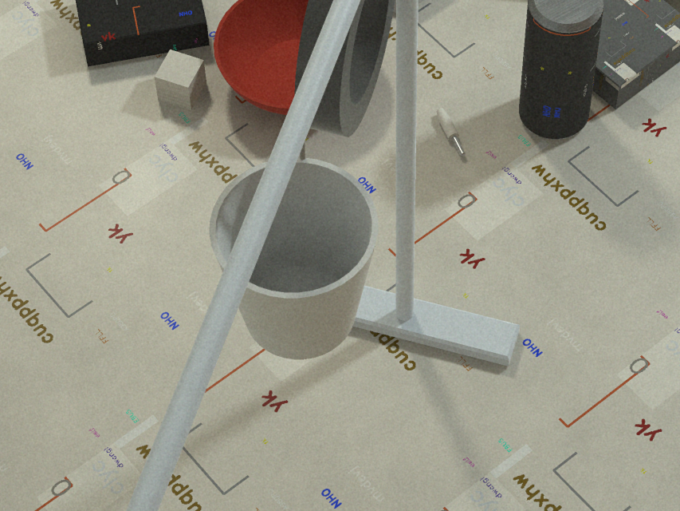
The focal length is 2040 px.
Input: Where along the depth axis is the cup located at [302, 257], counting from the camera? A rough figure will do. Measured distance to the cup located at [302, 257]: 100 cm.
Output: 100 cm
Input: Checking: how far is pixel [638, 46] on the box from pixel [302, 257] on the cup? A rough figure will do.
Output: 57 cm
